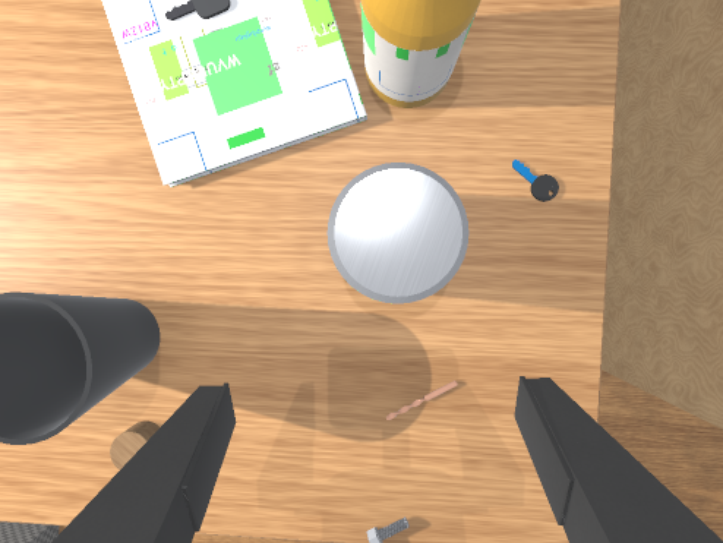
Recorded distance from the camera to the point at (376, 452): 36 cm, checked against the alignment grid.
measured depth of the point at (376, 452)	36 cm
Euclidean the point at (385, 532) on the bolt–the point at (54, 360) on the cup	27 cm
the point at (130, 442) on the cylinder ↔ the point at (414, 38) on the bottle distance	32.9 cm
